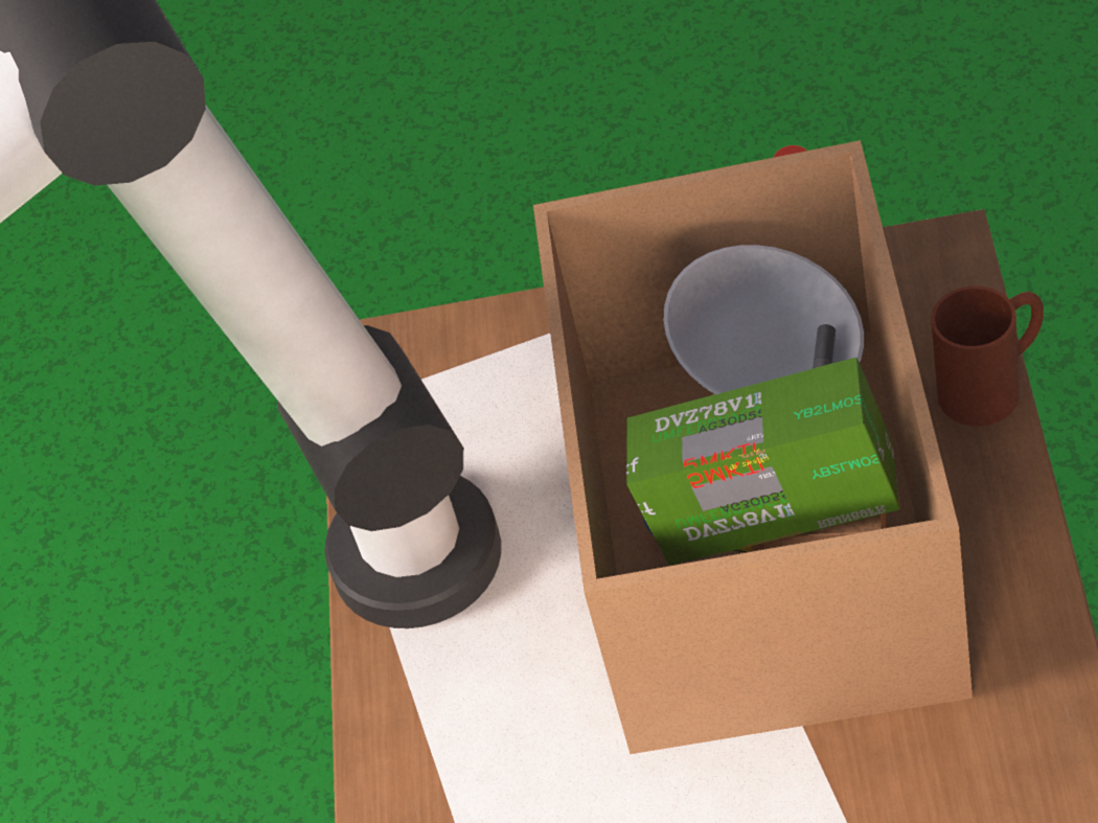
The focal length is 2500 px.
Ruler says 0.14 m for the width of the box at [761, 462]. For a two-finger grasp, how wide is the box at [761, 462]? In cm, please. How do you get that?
Actual span: about 14.0 cm (your figure)
Answer: 14.0 cm
